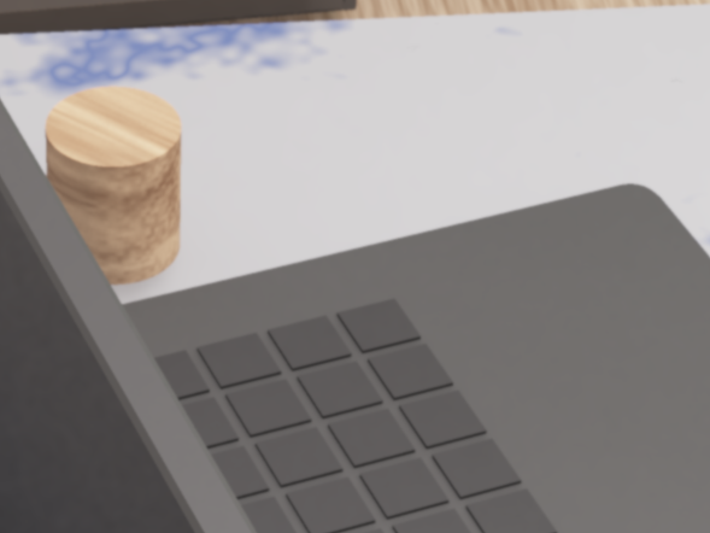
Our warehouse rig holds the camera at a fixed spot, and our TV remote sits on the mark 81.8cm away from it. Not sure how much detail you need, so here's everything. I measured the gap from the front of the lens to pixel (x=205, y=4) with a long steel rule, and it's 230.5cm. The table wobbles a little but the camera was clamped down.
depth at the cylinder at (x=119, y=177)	92.7cm
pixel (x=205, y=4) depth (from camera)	230.5cm
